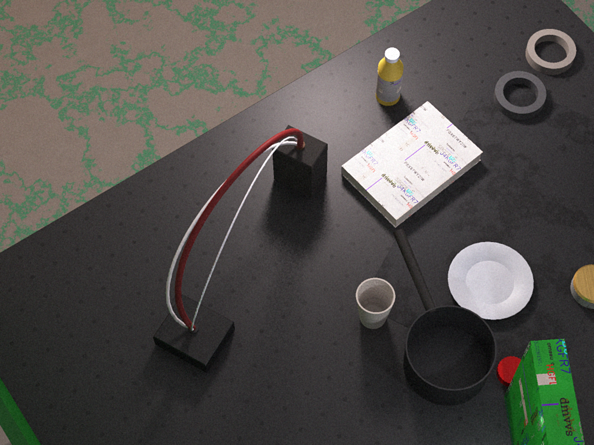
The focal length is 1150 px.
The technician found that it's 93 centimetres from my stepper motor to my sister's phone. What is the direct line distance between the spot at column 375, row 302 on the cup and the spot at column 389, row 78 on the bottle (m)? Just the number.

0.48

